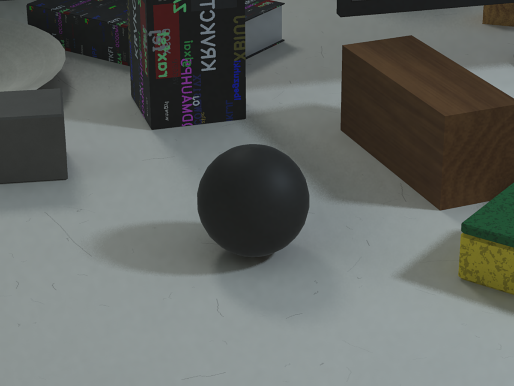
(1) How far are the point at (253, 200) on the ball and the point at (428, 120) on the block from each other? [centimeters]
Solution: 15.1
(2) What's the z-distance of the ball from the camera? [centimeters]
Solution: 79.6
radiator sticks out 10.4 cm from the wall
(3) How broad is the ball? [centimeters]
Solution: 6.5
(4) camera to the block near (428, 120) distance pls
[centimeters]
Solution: 88.6
